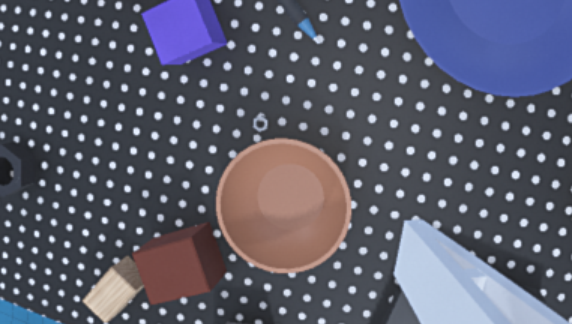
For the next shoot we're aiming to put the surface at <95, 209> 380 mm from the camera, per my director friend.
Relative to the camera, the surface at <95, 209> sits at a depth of 465 mm.
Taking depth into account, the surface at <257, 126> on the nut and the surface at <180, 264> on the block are 109 mm apart.
